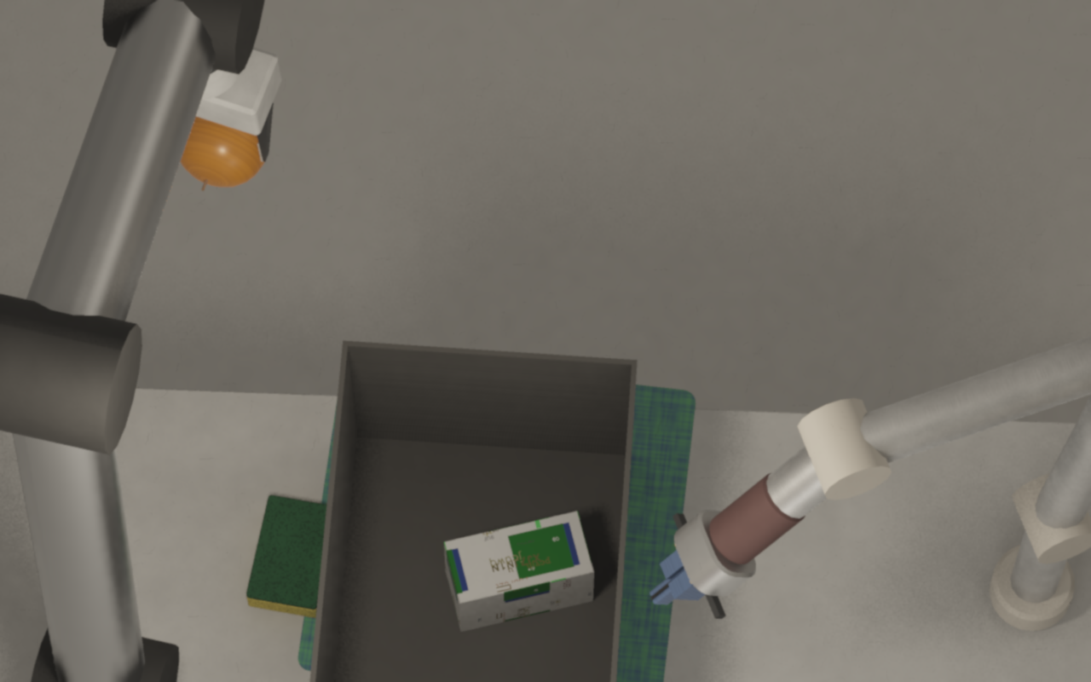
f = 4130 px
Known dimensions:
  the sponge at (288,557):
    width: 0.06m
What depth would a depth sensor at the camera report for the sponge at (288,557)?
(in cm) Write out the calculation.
Physical span: about 6.0 cm (as stated)
Opposite edges: (256, 549), (320, 561)
Span in the image = sqrt((320 - 256)^2 + (561 - 549)^2) = 65 px
Distance = focal length * physical span / span in the image = 4130 * 6.0 / 65 = 381.2 cm
